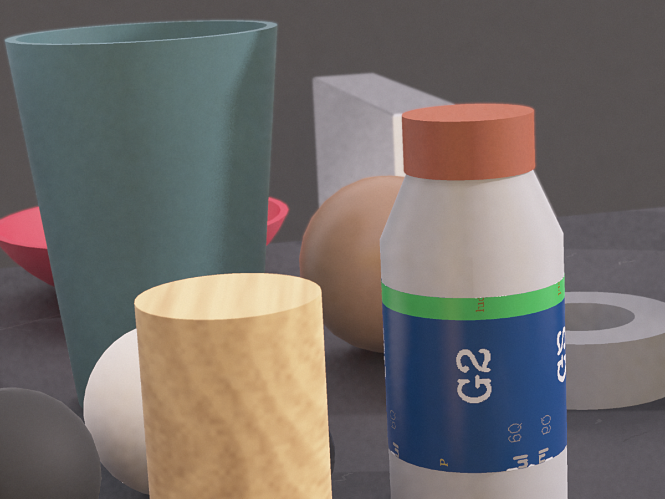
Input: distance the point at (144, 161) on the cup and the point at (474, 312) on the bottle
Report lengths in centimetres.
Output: 11.9
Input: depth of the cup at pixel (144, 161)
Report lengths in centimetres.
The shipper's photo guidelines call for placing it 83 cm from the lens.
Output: 41.4
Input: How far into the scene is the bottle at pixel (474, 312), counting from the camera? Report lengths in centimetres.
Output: 33.7
